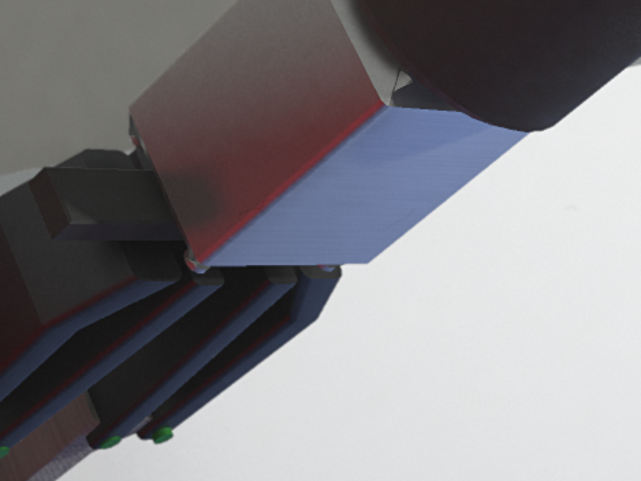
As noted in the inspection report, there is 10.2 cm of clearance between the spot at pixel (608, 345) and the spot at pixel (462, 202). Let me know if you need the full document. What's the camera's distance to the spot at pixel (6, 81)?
241.9 cm
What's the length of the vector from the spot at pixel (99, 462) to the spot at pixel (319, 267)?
40.5 cm
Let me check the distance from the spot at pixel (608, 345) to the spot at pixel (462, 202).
10.2 cm
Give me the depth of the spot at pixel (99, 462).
76.2 cm
